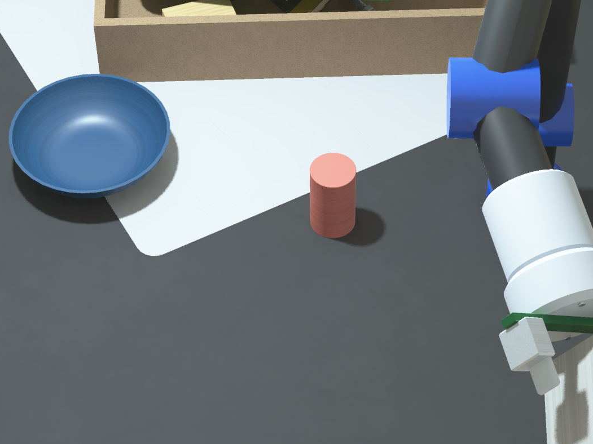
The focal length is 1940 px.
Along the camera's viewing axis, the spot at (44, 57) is 6 feet out.
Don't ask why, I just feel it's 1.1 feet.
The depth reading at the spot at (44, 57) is 6 feet.
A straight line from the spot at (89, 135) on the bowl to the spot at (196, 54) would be 0.4 feet long.
